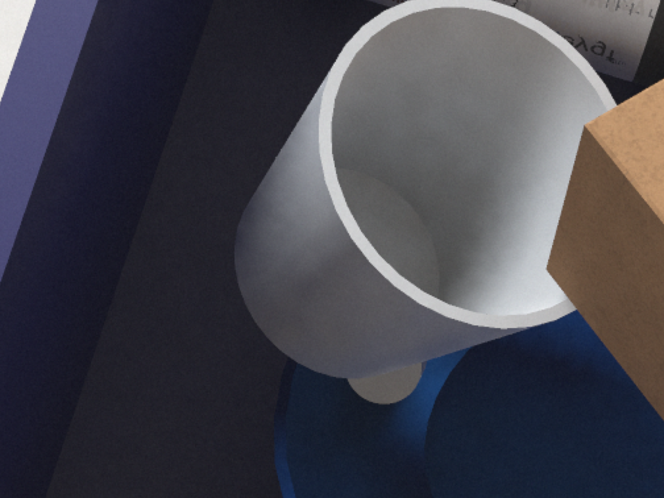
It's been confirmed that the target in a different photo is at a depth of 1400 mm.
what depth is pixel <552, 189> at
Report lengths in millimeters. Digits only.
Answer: 795
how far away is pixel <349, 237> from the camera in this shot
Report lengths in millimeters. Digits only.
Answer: 739
